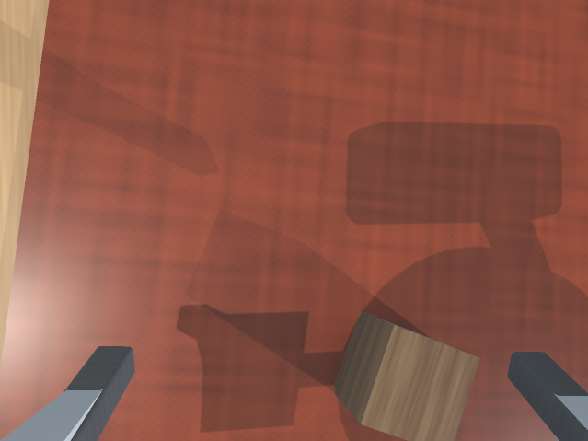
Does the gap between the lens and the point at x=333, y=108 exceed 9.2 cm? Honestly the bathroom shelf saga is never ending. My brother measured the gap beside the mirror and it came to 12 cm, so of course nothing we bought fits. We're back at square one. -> Yes.
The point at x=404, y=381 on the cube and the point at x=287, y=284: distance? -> Around 4.3 cm, point to point.
